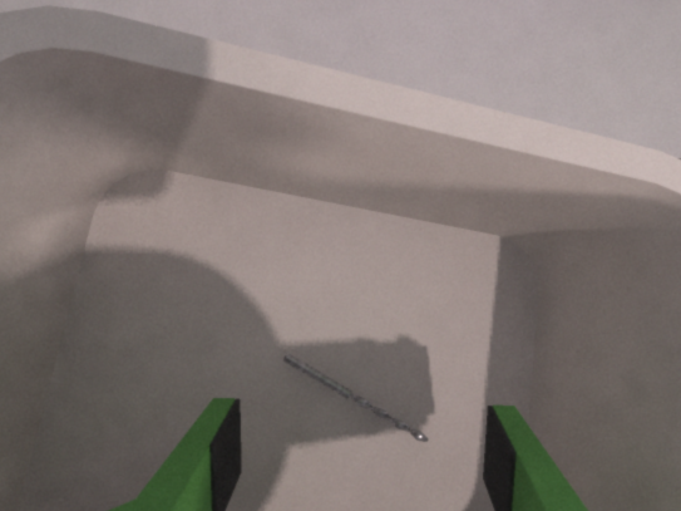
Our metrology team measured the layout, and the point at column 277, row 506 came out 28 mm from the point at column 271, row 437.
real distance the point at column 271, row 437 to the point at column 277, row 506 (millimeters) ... 28
